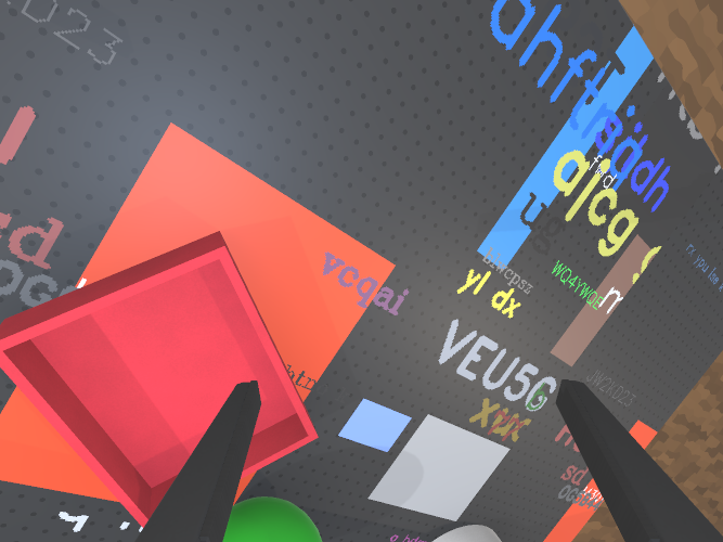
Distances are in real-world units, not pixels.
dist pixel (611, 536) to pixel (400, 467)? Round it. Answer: Just about 222 cm.
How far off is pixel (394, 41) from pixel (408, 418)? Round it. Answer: Looks like 20 cm.
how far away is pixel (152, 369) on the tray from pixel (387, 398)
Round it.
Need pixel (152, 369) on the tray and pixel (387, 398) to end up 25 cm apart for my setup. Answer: I get 13 cm.
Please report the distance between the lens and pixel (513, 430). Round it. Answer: Approximately 31 cm.
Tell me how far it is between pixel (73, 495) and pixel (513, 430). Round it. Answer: Roughly 26 cm in a straight line.
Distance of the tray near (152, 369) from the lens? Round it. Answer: Its depth is about 19 cm.
